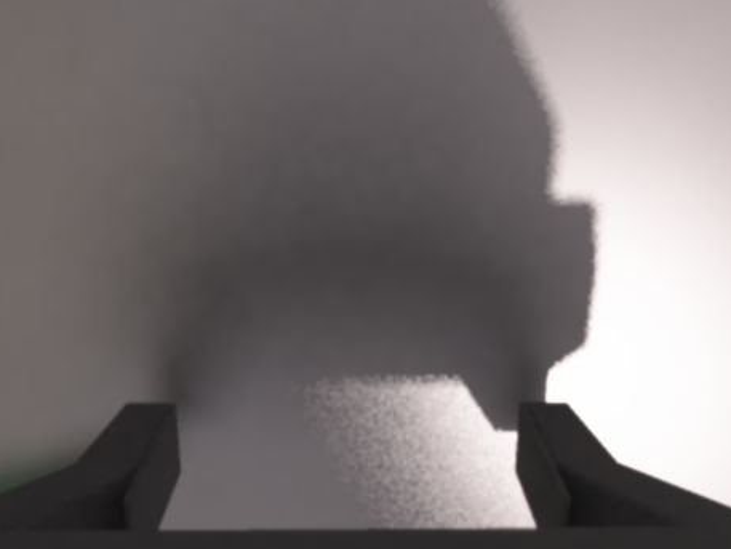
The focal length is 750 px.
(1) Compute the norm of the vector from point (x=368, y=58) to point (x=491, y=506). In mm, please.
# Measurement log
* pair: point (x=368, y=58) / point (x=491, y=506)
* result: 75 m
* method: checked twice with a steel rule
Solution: That 75 m doesn't fit this picture. I'd estimate 75 mm.
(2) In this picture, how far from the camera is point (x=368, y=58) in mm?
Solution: 102 mm
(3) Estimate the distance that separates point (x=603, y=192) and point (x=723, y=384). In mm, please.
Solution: 38 mm
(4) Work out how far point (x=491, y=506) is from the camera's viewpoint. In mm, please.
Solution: 125 mm
